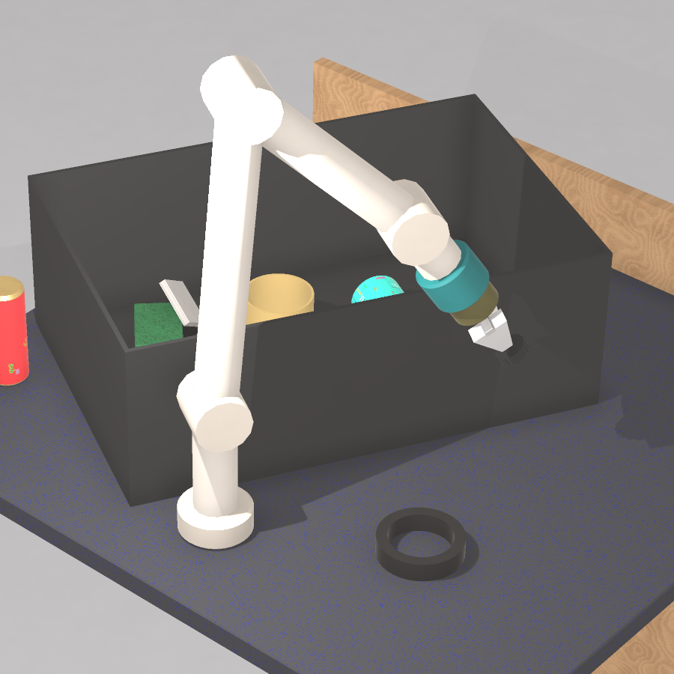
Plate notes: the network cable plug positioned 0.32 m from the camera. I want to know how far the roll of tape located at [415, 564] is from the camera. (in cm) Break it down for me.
True span ~ 10.1 cm
Opposite edges: (375, 544), (465, 544)
Span in pixels = 465 - 375 = 90 px
Focal length ~ 2620 px
Distance from the camera = focal length * true span / span in pixels = 2620 * 10.1 / 90 = 294.0 cm
